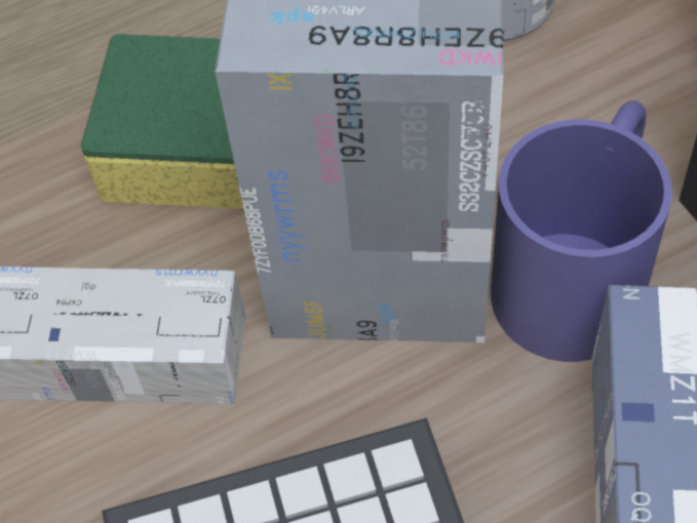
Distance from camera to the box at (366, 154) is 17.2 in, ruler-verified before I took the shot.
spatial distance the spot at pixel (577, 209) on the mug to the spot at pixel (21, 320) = 9.5 in
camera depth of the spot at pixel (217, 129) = 22.2 in
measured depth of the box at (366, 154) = 17.2 in
